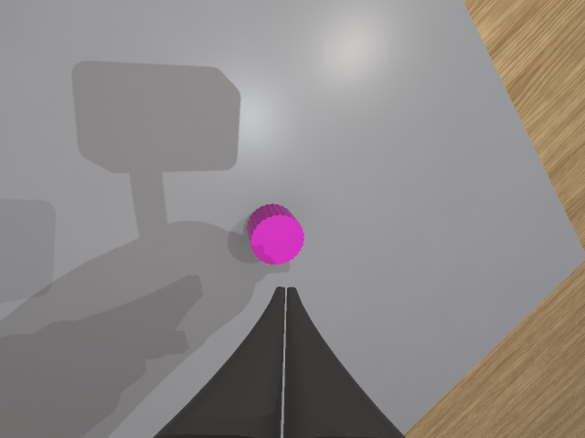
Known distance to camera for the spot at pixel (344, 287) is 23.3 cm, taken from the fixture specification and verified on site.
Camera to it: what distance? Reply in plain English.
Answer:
It's 23.3 cm away.
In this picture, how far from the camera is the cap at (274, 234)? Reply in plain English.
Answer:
The camera is 17.1 cm from the cap at (274, 234).
